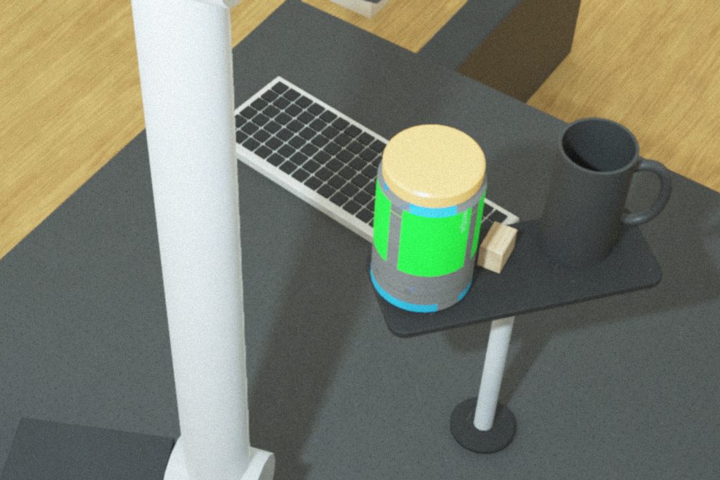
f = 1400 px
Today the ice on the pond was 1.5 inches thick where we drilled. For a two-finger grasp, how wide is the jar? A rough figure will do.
3 inches

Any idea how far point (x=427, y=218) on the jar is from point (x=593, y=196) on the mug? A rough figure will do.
6 inches

